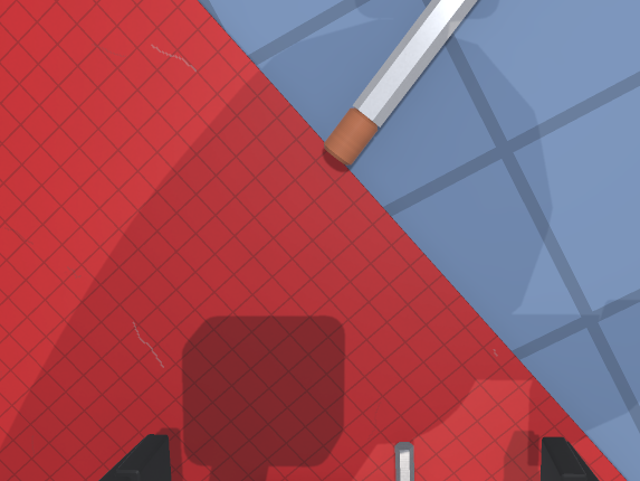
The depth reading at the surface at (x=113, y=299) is 18.3 centimetres.
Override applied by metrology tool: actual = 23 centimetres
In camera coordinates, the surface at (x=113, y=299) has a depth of 23 centimetres.
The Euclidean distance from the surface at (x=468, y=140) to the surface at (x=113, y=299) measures 15.1 centimetres.
